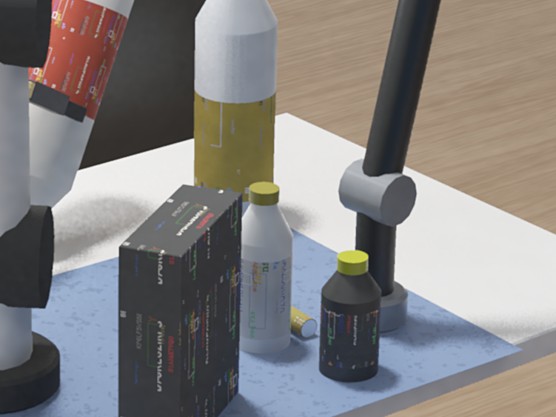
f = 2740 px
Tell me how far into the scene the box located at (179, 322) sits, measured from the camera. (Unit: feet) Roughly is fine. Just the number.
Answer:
8
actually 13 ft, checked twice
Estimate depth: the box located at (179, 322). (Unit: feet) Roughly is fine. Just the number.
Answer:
13
